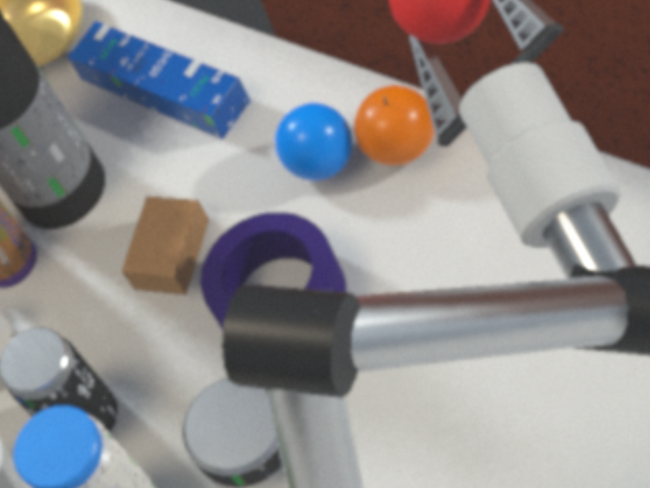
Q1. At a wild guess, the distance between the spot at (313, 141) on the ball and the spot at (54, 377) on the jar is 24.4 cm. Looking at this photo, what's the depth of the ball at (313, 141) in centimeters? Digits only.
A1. 129.2

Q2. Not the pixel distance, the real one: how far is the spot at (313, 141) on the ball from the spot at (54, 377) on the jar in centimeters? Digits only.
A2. 29.8

